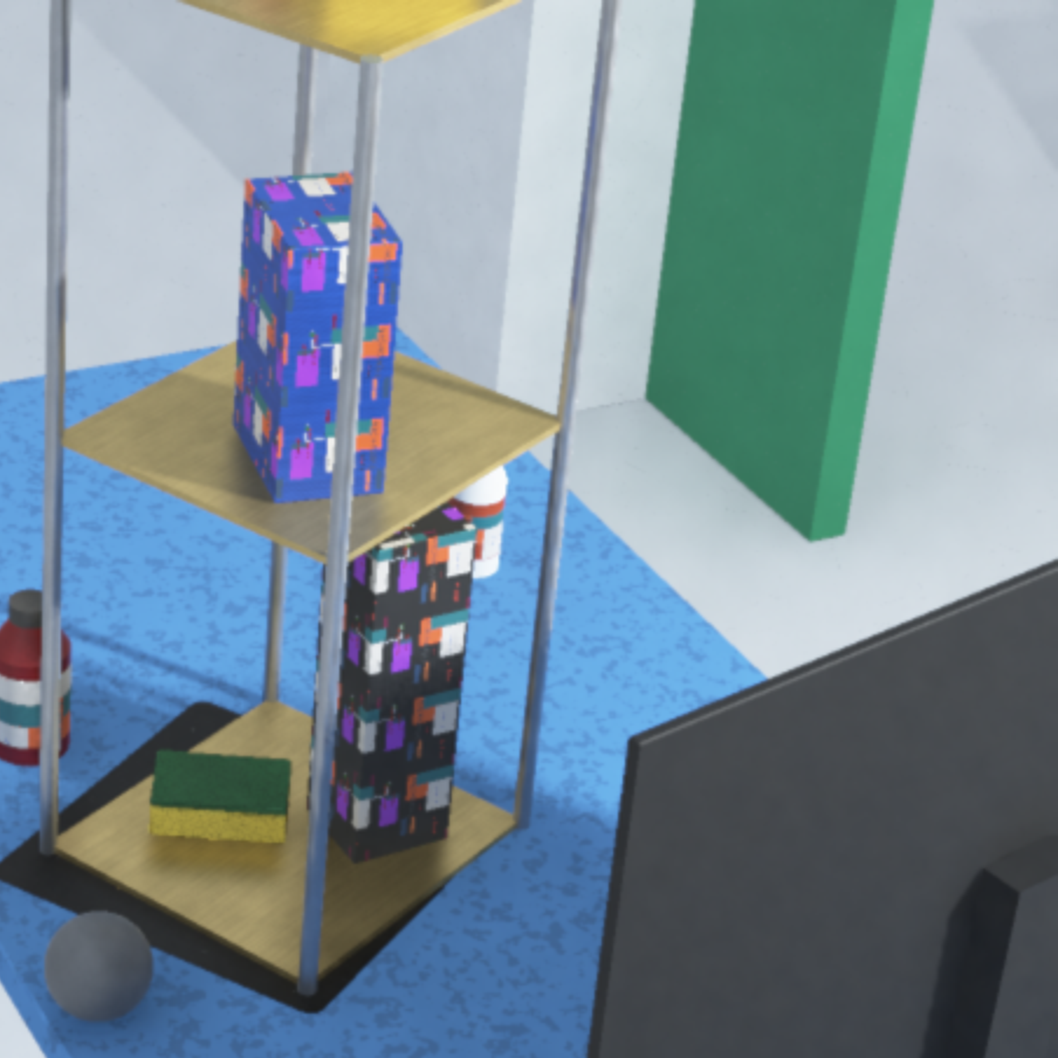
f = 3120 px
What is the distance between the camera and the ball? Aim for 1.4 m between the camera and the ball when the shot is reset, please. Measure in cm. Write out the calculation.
Real size ≈ 6.5 cm
Endpoints: (45, 966), (153, 966)
Apparent size = 153 - 45 = 108 px
Depth = focal length * real size / apparent size = 3120 * 6.5 / 108 = 187.8 cm
